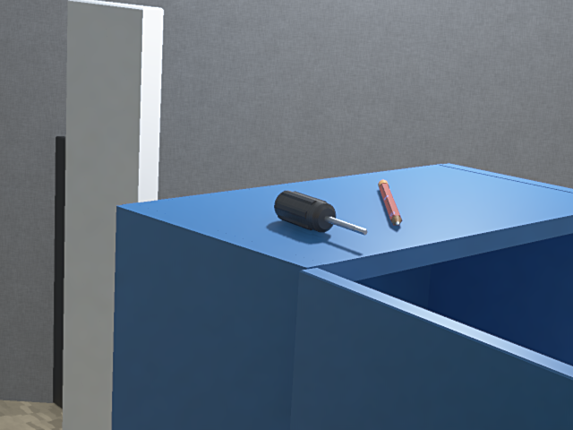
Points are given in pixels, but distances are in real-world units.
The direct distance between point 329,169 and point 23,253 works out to 1039 millimeters.
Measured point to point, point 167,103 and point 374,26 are 696 millimeters apart.
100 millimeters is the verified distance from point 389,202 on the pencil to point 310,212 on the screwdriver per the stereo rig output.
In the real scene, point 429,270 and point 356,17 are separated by 2426 millimeters, point to point.
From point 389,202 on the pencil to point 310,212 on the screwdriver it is 100 millimeters.
